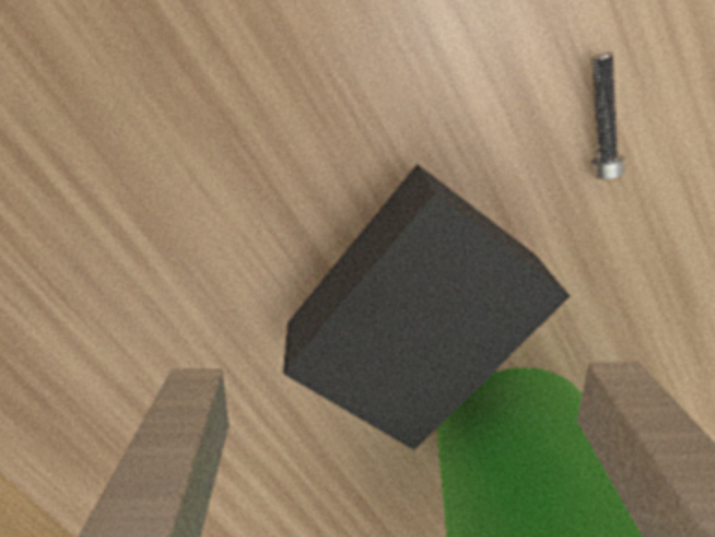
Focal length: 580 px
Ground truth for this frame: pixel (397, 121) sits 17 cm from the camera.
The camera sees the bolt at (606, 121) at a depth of 16.7 cm.
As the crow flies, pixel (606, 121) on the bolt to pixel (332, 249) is 8.8 cm.
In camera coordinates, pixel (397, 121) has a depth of 17 cm.
